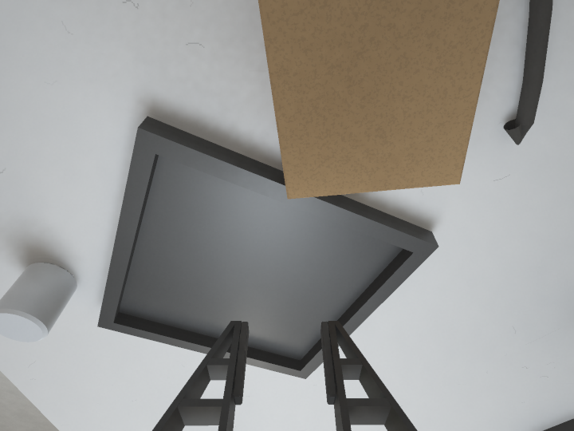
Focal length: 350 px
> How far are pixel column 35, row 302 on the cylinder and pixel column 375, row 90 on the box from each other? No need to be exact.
18cm
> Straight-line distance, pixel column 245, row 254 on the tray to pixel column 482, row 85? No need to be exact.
12cm
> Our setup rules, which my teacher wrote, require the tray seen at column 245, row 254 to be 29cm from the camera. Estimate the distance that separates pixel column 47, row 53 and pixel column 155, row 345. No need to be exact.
18cm
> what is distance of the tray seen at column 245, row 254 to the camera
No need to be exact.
17cm
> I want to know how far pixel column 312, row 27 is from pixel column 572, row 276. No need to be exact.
19cm
